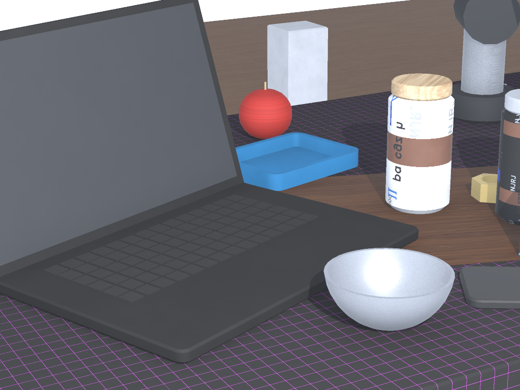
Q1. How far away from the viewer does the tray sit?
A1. About 1.36 m.

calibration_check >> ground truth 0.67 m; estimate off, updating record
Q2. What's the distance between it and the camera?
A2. 0.67 m.

